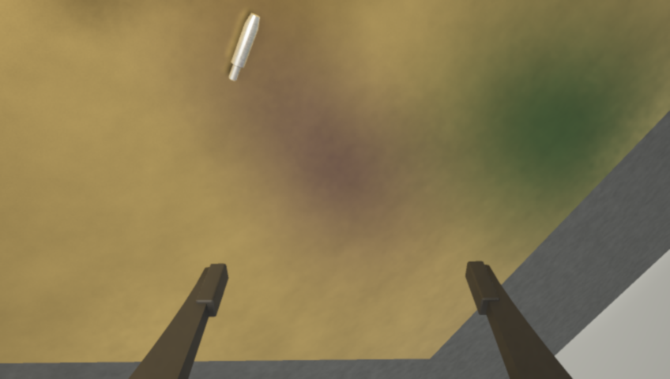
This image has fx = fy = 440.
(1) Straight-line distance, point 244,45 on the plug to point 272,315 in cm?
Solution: About 31.2 cm
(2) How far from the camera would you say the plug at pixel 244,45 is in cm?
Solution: About 28.1 cm
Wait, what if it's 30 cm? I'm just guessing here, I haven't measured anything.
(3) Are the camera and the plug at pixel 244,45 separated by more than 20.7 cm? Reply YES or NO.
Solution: YES
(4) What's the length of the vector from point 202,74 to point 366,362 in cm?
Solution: About 213.8 cm
